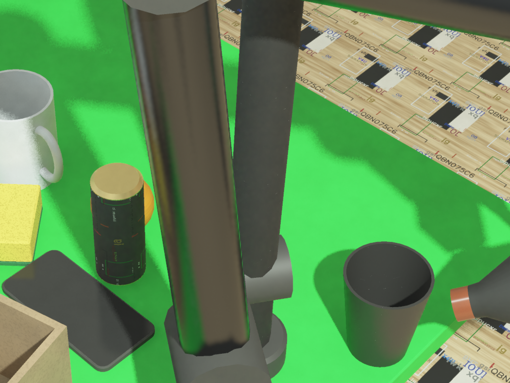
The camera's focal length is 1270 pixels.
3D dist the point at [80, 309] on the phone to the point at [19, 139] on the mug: 20 centimeters
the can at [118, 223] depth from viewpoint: 127 centimeters
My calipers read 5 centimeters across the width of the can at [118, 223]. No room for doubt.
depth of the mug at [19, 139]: 133 centimeters
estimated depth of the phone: 126 centimeters
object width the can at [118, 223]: 5 centimeters
